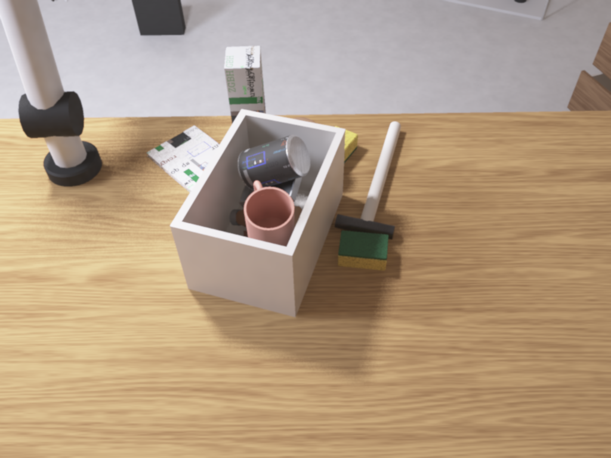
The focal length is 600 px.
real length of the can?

0.125m

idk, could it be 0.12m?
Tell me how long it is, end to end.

0.125m

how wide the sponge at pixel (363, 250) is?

0.084m

